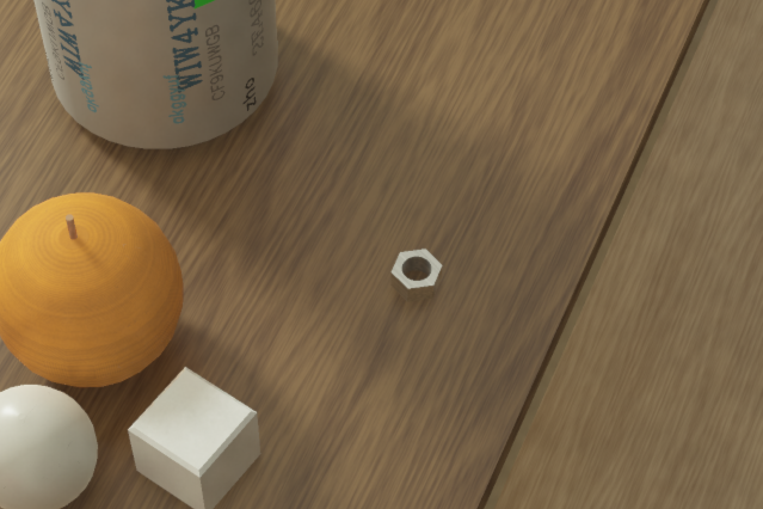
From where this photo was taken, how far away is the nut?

616 mm

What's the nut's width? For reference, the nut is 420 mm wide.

420 mm can't be right. It looks like about 18 mm.

